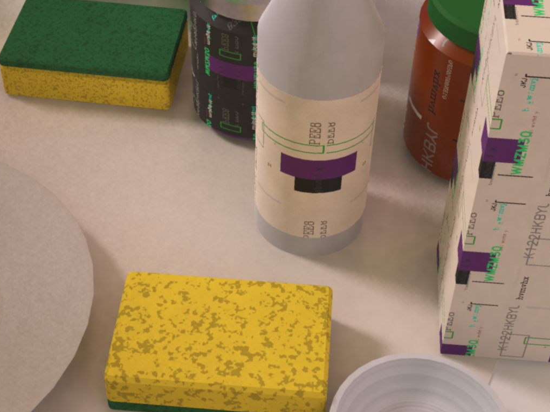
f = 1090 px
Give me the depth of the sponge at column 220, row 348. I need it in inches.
20.3 inches
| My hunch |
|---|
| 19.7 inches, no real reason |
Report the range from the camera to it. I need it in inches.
20.3 inches
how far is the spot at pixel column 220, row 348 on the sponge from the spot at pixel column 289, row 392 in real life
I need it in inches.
1.6 inches
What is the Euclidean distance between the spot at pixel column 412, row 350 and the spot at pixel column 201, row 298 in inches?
4.3 inches
